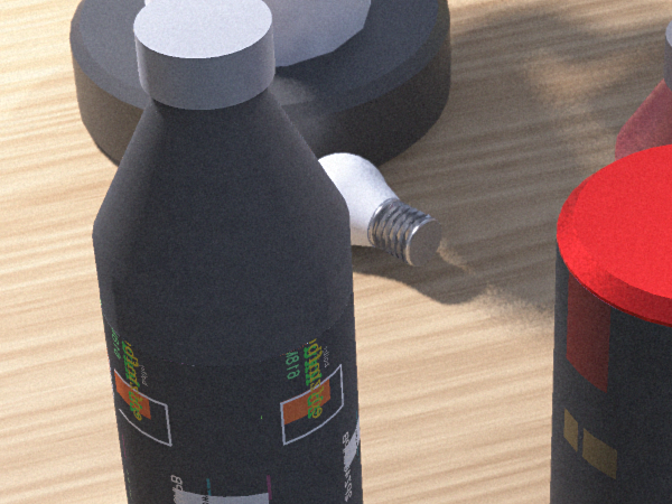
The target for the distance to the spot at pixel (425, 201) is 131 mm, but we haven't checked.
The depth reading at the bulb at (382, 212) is 687 mm.
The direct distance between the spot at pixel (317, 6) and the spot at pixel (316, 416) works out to 241 mm.
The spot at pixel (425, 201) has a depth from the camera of 727 mm.
